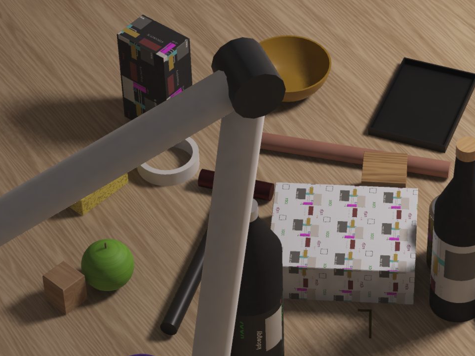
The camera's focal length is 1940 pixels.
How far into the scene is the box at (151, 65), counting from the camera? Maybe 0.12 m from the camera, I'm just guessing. It's about 2.86 m away.
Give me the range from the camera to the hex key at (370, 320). Close to 2.68 m.
